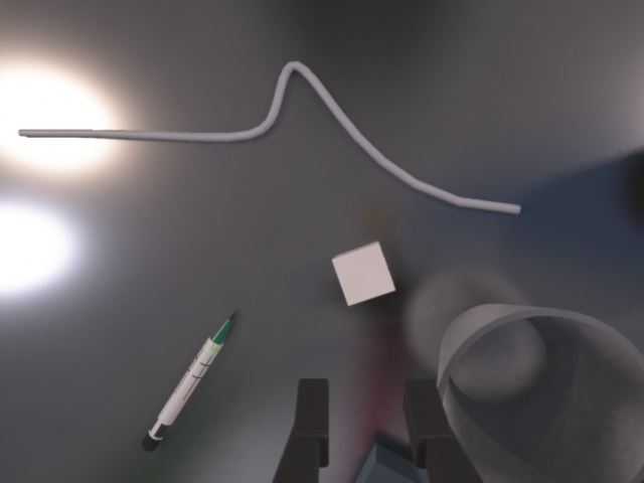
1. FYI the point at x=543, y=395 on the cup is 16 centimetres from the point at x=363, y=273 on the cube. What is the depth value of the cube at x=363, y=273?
31 centimetres
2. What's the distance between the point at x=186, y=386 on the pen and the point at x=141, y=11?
31 centimetres
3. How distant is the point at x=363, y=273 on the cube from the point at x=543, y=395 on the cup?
16 centimetres
